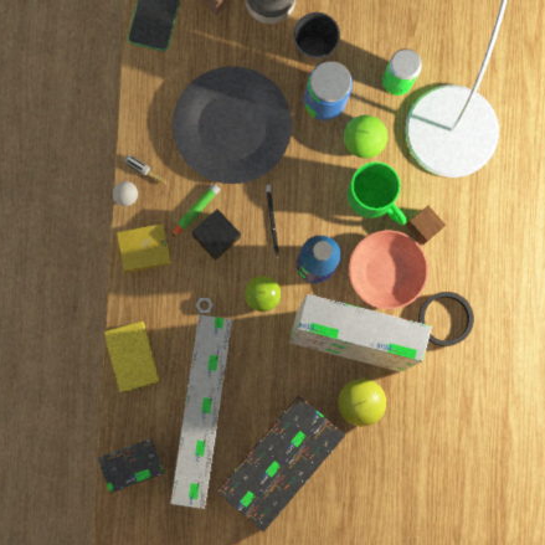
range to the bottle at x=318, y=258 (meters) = 2.8
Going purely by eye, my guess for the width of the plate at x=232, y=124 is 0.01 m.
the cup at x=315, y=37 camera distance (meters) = 3.03
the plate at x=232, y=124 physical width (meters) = 0.2
